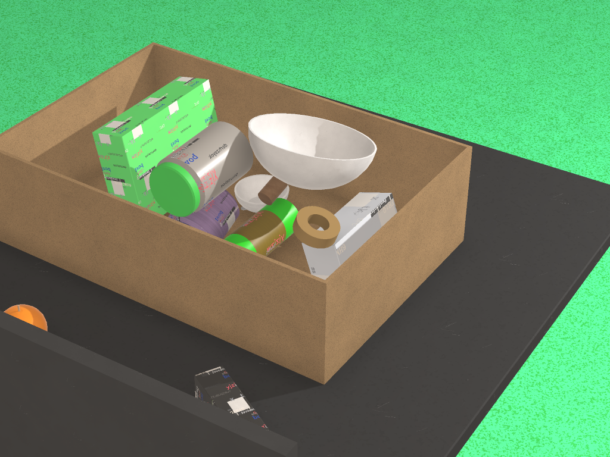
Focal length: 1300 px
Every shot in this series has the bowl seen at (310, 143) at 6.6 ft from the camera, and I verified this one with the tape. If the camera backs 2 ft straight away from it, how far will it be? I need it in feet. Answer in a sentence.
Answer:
It works out to 8.6 ft.
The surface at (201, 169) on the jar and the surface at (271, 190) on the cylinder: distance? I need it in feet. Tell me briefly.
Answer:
0.6 ft
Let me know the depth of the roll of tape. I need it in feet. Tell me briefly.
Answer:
5.9 ft from the camera.
